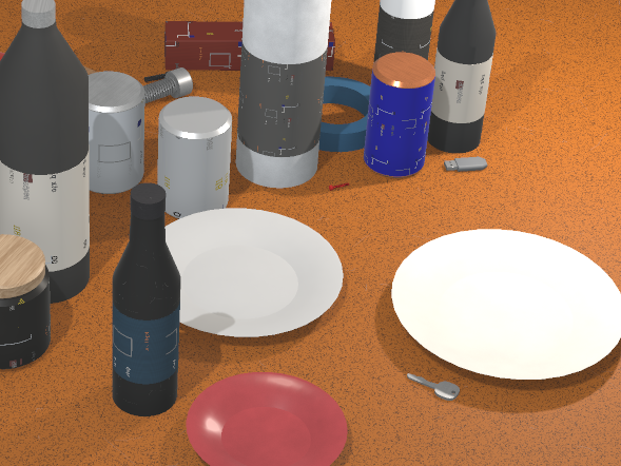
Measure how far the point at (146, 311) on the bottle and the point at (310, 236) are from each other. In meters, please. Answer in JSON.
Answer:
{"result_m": 0.3}
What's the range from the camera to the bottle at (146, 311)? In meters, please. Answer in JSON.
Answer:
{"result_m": 1.7}
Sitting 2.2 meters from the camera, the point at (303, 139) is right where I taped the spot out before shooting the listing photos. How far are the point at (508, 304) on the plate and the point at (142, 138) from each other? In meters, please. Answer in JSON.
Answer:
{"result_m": 0.5}
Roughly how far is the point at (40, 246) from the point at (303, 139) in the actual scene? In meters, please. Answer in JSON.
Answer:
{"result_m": 0.4}
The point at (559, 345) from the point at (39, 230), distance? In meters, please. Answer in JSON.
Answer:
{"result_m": 0.6}
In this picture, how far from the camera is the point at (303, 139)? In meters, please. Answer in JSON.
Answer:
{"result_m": 2.2}
